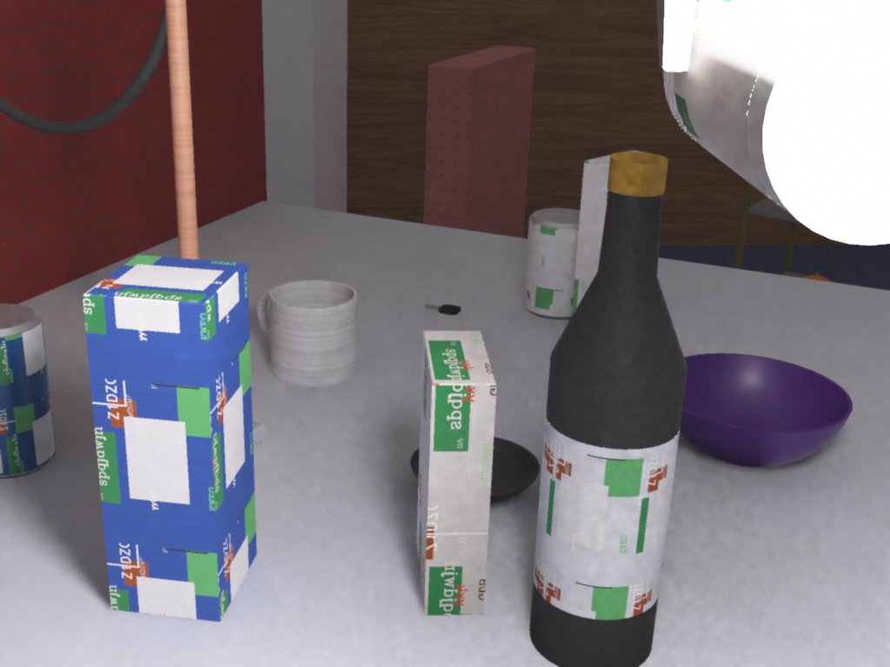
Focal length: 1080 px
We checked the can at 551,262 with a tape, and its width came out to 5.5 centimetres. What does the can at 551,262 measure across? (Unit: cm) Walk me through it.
True size = 5.5 cm (as stated)
Answer: 5.5 cm
